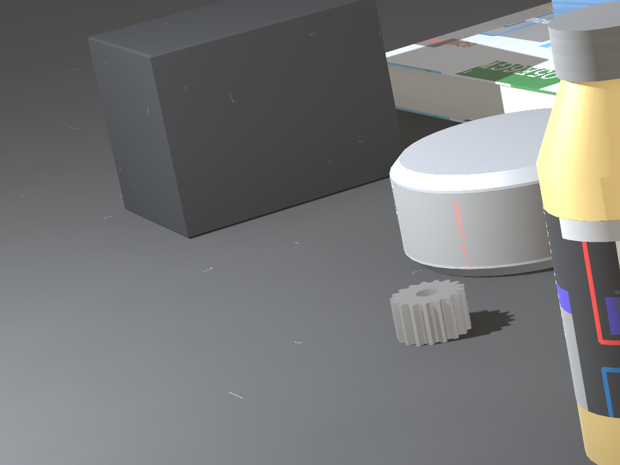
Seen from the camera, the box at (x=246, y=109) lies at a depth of 0.922 meters.
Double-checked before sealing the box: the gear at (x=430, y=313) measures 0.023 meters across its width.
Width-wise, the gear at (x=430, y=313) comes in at 0.023 meters.
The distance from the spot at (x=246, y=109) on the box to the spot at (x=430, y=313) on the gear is 0.195 meters.
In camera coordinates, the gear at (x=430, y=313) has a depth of 0.757 meters.
